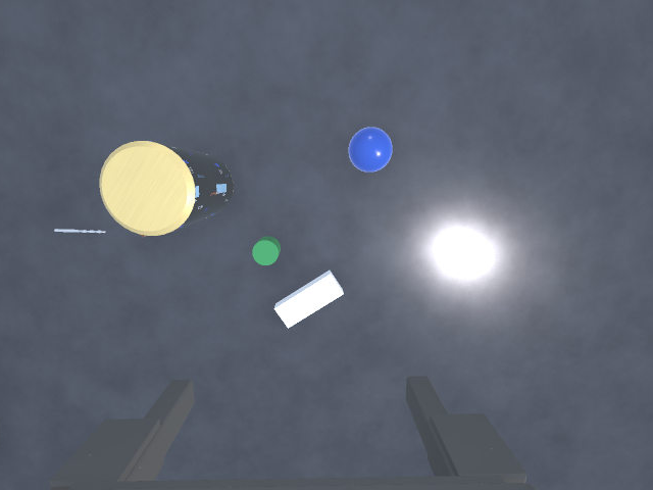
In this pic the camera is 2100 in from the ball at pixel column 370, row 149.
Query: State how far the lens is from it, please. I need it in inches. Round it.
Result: About 12 in, going by the photo. Is 2100 in a typo?
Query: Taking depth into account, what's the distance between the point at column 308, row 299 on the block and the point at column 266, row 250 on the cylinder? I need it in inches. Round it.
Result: 3 in.
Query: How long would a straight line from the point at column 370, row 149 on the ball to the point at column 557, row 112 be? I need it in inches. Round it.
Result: 8 in.
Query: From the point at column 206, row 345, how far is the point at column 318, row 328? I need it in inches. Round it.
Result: 5 in.
